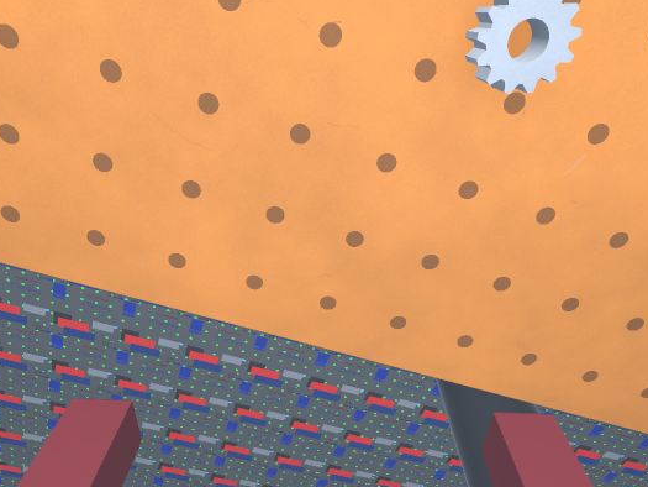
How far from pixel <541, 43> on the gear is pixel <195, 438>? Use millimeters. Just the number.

1384

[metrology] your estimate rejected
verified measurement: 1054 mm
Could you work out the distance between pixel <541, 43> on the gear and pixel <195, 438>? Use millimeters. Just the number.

1054

